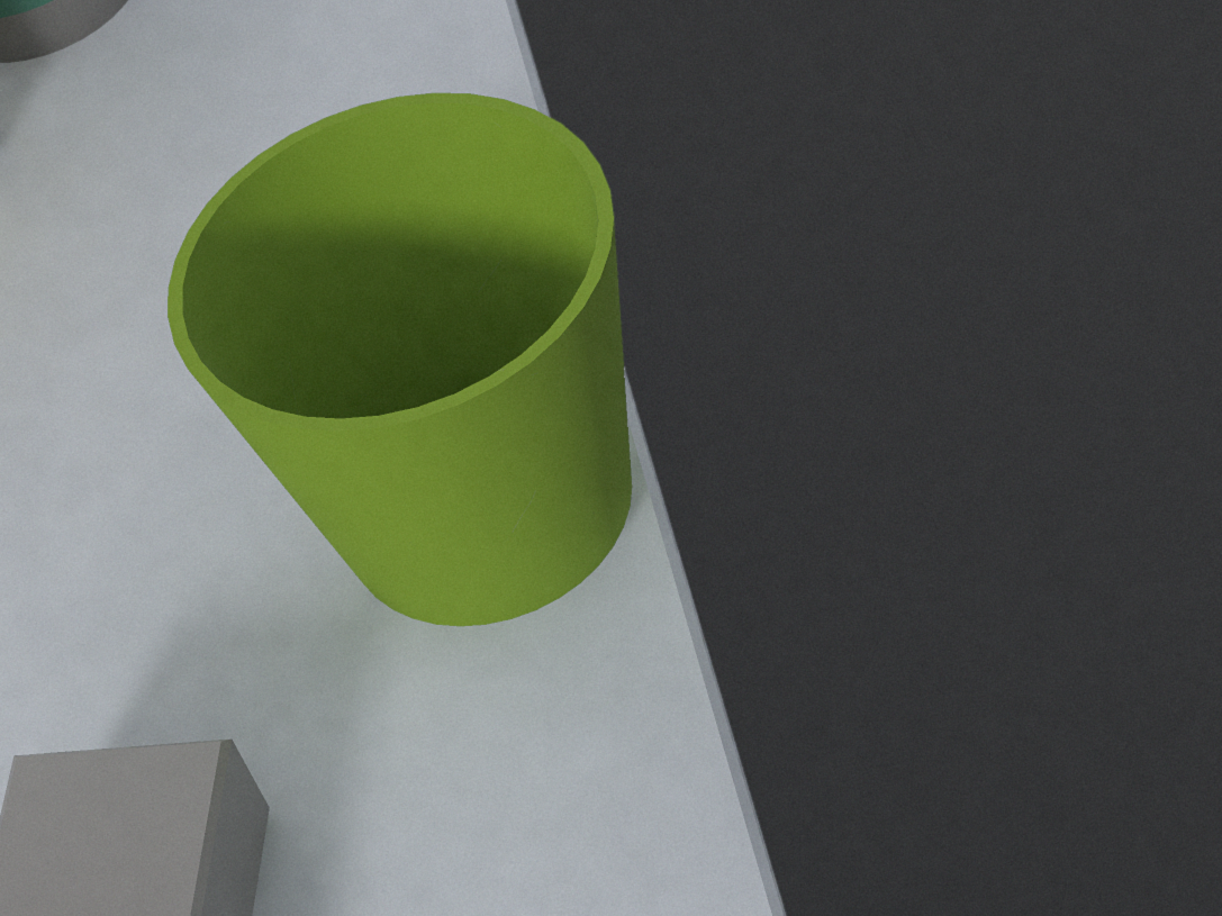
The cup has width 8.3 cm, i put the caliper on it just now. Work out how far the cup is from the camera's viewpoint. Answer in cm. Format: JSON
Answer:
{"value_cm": 63.9}
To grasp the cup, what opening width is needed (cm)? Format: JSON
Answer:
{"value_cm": 8.3}
